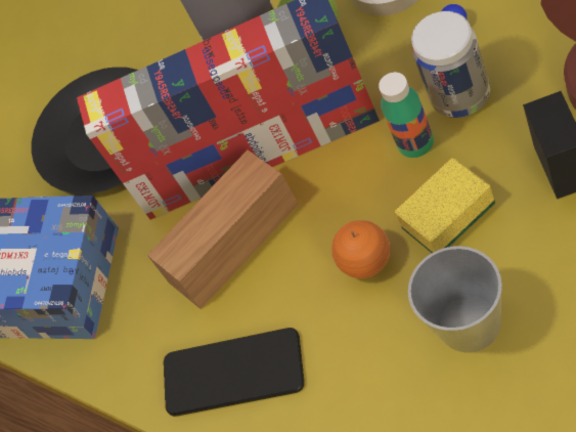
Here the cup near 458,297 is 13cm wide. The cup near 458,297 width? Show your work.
Physical size = 13.0 cm (your figure)
Answer: 13.0 cm
